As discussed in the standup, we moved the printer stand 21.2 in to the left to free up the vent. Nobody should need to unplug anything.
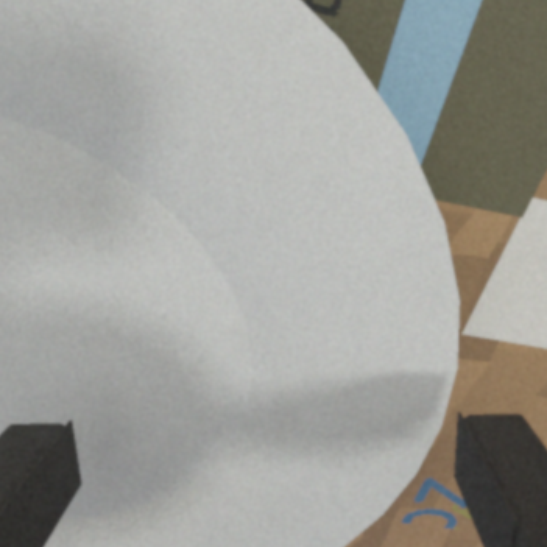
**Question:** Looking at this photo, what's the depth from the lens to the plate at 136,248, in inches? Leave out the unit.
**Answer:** 6.2

